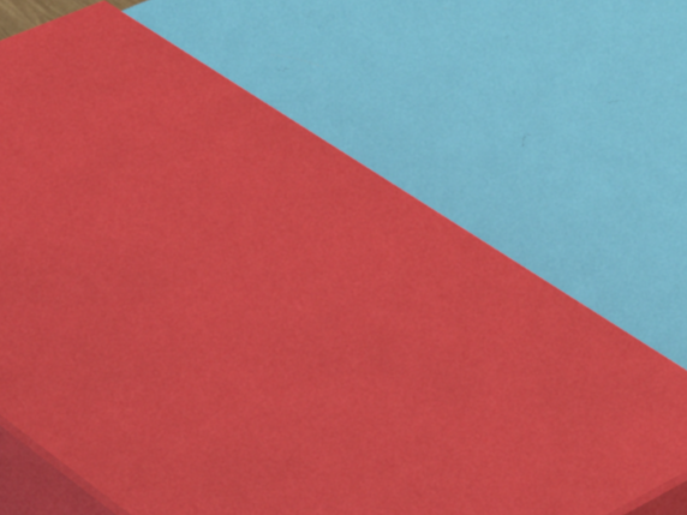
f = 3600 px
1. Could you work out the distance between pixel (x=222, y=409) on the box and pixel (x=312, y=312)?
about 2.6 cm
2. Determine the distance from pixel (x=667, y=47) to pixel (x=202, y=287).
about 15.2 cm
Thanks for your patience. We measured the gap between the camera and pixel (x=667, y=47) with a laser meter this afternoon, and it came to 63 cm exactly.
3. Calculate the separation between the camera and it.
63 cm
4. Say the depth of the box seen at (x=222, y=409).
about 48 cm
